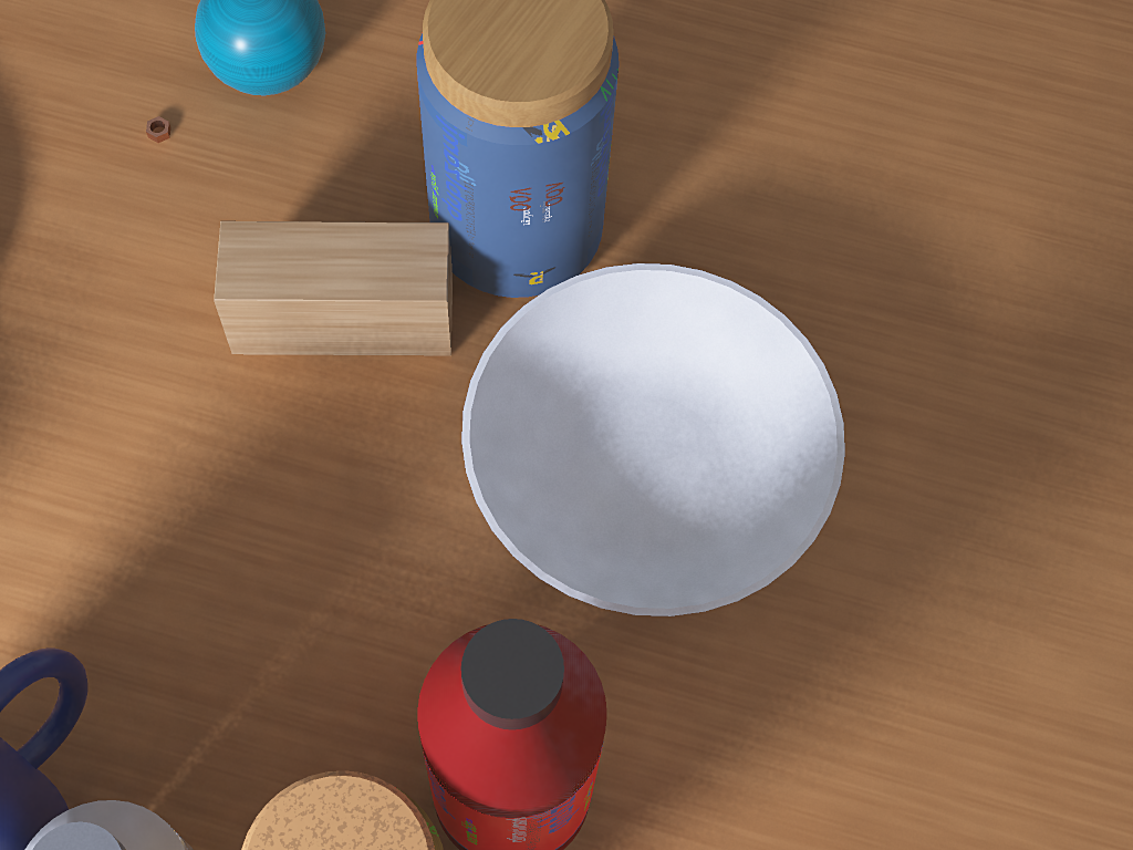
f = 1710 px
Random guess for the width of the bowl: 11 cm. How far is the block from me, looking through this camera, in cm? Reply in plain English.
The range from the camera to the block is 68.1 cm.
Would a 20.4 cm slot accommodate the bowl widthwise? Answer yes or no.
Yes
